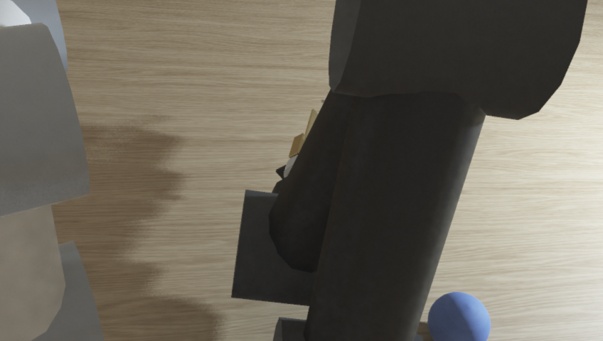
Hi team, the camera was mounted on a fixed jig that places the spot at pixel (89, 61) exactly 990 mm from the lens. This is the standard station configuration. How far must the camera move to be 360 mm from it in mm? 630 mm
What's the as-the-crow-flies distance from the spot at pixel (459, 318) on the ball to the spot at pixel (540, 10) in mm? 426 mm
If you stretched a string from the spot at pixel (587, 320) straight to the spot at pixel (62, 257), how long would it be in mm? 676 mm
